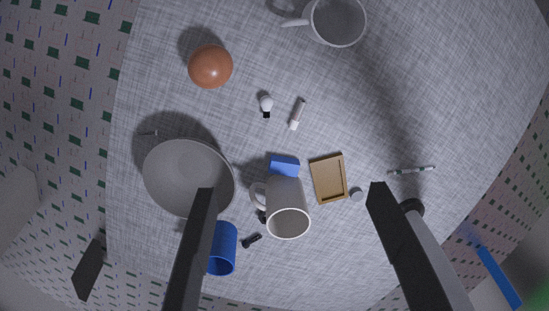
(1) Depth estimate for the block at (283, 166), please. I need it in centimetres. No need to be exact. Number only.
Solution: 43
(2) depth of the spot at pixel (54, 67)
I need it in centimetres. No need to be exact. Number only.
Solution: 108
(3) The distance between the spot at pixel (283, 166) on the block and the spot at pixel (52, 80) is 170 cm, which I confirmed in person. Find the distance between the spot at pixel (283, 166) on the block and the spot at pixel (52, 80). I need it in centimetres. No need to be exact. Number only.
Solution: 170
